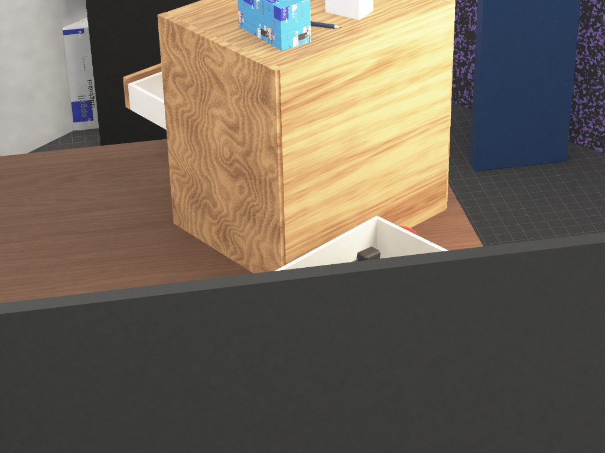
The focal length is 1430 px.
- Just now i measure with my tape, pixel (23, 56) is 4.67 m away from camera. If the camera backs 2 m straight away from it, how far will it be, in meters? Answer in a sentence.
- It works out to 6.67 m.
